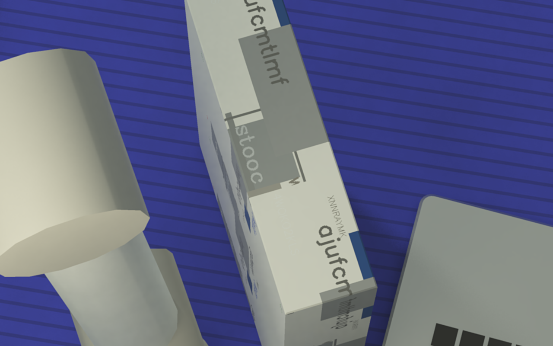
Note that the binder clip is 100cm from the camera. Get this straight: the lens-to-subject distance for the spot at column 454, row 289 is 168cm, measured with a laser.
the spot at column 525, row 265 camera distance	169cm
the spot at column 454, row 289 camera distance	168cm
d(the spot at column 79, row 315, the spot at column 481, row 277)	52cm
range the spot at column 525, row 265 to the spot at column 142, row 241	58cm
